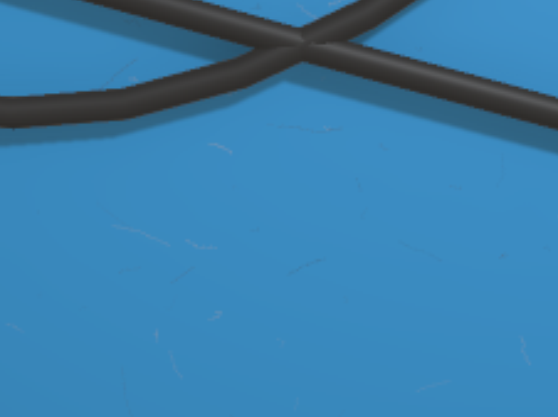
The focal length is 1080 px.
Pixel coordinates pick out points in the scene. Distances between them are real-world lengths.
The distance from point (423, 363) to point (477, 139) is 4.7 cm.
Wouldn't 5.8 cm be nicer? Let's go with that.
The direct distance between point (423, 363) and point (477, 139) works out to 4.7 cm.
